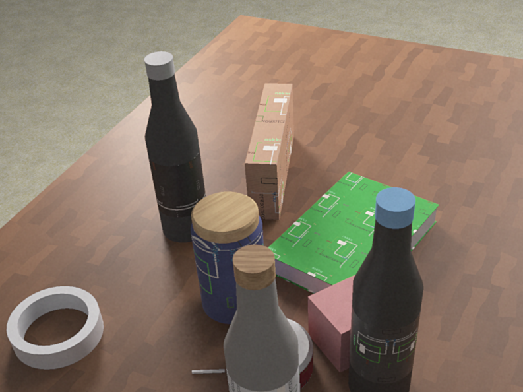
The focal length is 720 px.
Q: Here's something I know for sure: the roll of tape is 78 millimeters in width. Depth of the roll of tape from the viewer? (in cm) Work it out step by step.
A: True span = 7.8 cm (your figure)
Endpoints: (10, 342), (100, 312)
Span in the image = √((100 - 10)² + (342 - 312)²) = 95 px
Distance from the camera = focal length · true span / span in the image = 720 · 7.8 / 95 = 59.1 cm
